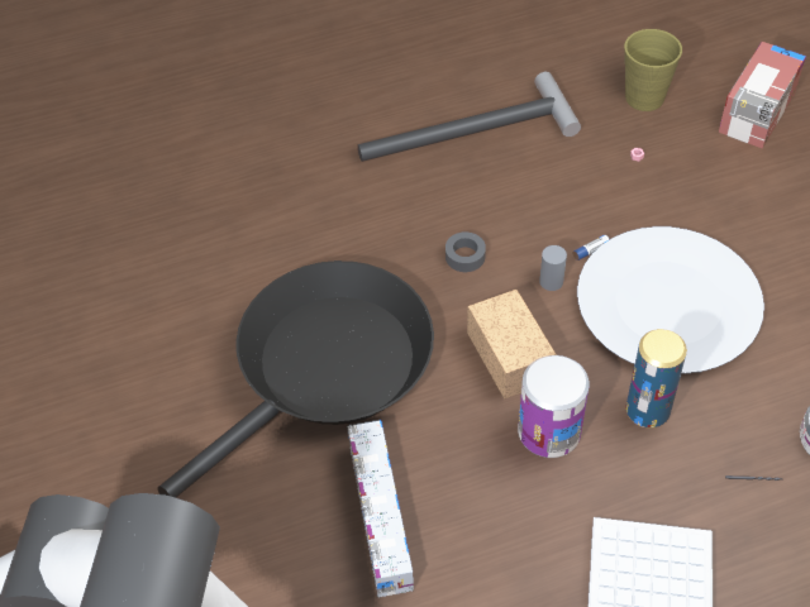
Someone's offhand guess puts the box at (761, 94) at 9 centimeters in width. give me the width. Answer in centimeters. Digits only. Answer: 8
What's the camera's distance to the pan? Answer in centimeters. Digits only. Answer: 157
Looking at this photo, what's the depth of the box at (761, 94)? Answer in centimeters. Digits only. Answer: 173
